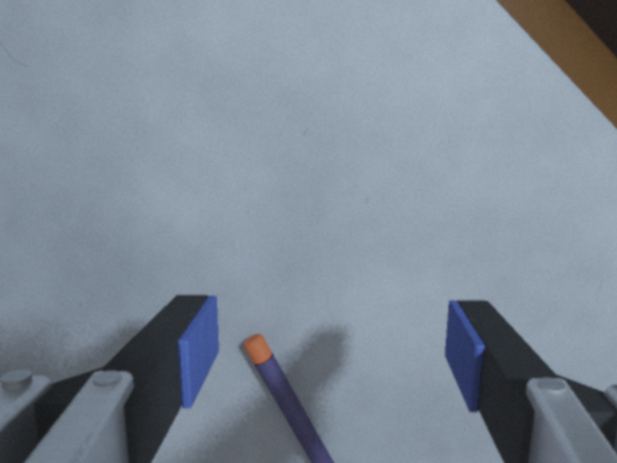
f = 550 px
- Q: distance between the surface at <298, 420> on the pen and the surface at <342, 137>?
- Roughly 12 centimeters.
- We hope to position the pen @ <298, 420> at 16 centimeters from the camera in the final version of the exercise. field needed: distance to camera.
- Roughly 23.2 centimeters.
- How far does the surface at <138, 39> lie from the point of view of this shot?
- Roughly 20.1 centimeters.
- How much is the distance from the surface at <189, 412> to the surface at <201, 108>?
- Roughly 13.1 centimeters.
